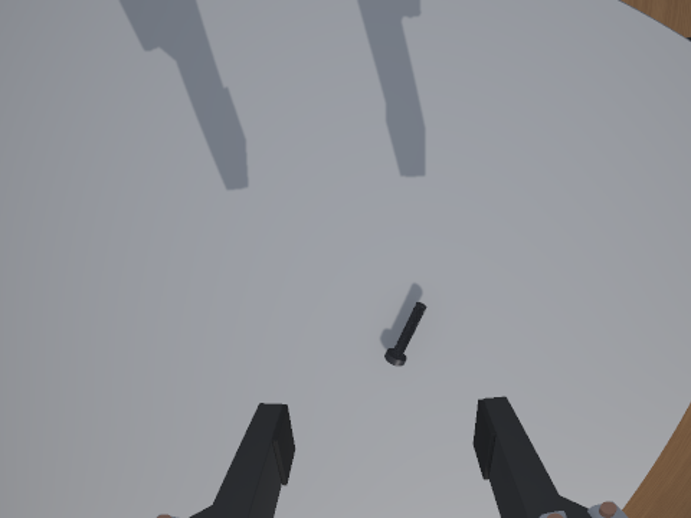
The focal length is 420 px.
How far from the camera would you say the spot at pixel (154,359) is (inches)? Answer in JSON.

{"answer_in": 8.9}

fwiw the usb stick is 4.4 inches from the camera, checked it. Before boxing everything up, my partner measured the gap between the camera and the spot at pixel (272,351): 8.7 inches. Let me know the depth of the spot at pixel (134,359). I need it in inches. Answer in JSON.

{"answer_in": 9}

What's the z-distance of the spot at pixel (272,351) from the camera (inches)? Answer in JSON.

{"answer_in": 8.7}

